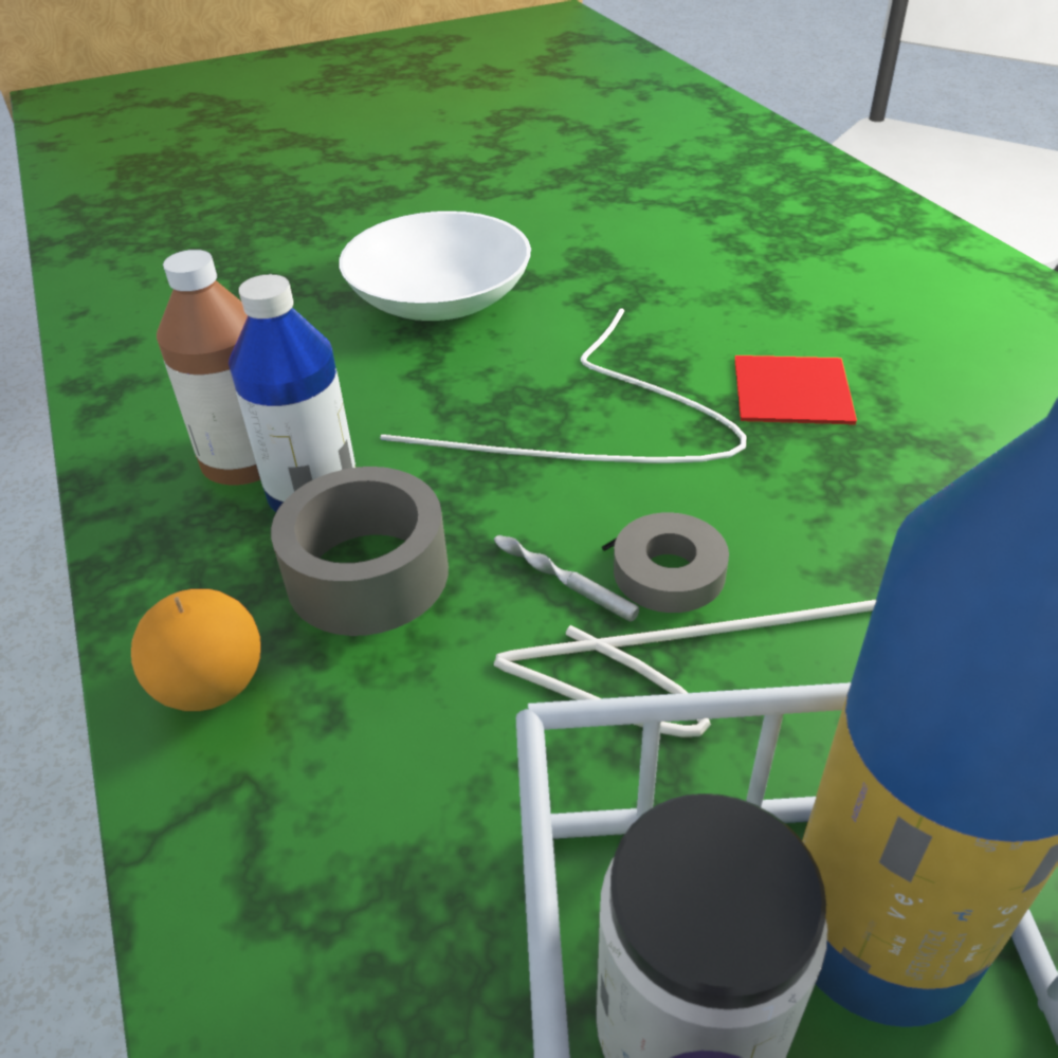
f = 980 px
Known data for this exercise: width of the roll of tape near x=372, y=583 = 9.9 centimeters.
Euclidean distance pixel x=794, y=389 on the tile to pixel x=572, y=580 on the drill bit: 27.4 centimeters
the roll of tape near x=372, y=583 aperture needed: 9.9 centimeters
